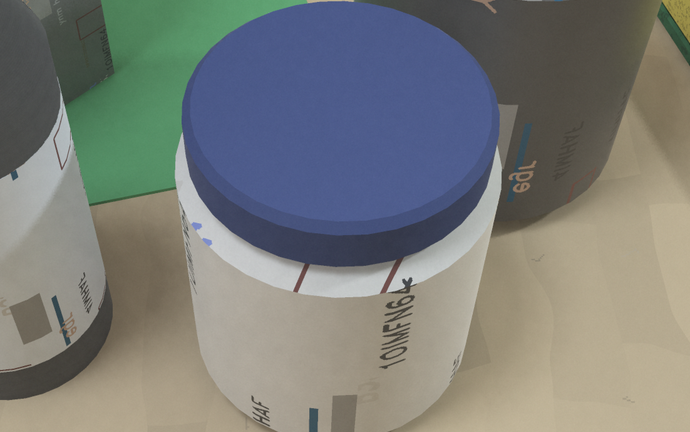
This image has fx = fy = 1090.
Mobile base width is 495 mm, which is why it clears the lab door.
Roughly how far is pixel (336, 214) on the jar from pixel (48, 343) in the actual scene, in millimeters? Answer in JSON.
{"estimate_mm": 104}

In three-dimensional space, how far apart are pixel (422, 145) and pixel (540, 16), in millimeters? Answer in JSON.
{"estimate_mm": 57}

